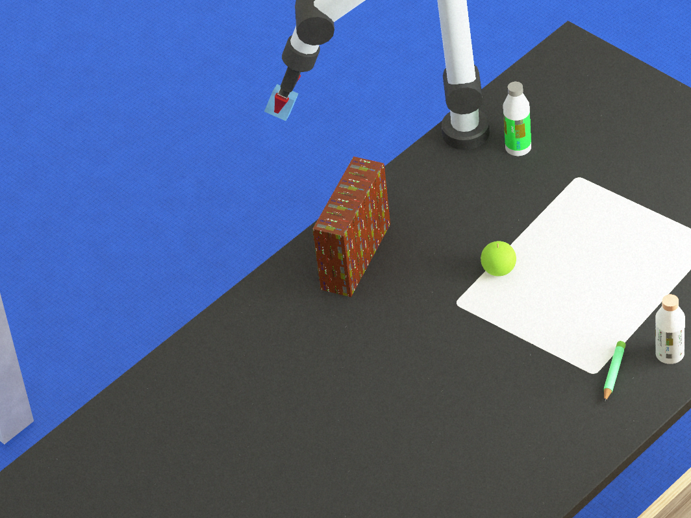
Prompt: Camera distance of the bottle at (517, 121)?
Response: approximately 17.1 feet

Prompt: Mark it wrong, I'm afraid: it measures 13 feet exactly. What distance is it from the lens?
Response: 13 feet

